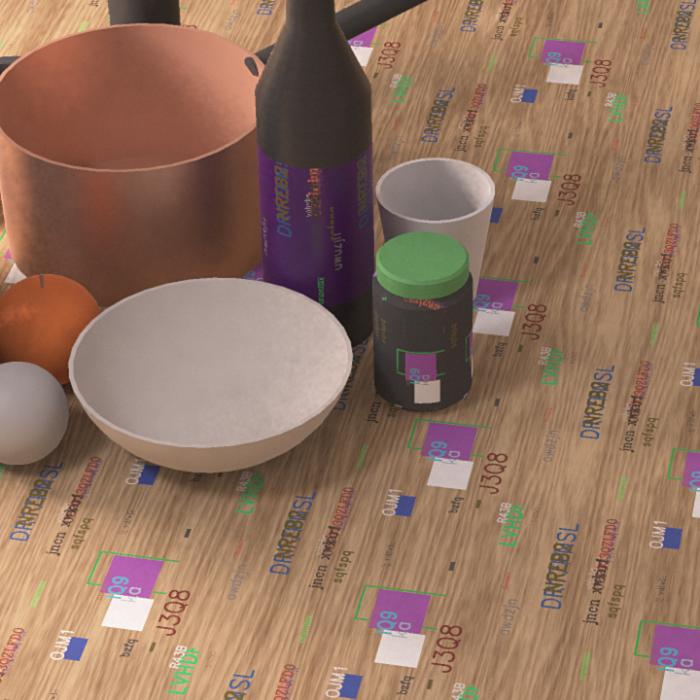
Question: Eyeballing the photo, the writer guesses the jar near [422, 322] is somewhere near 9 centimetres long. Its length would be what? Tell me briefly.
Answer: 12 centimetres, roughly.

